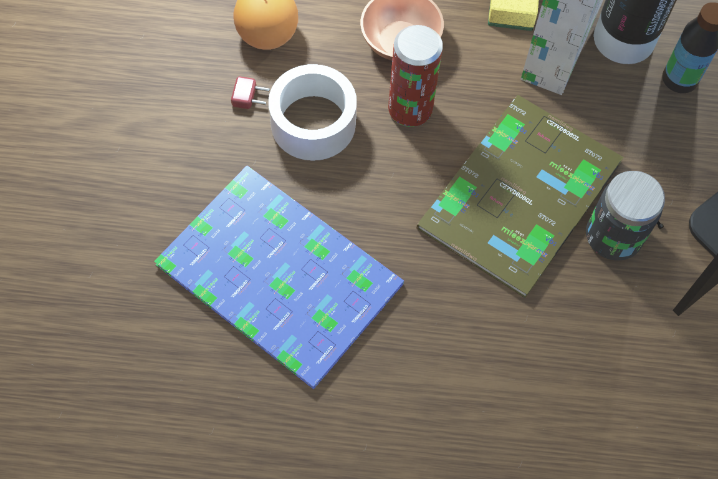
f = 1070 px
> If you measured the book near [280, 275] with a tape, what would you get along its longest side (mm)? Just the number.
230
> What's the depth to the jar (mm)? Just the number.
1108
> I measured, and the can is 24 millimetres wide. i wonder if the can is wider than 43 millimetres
No.
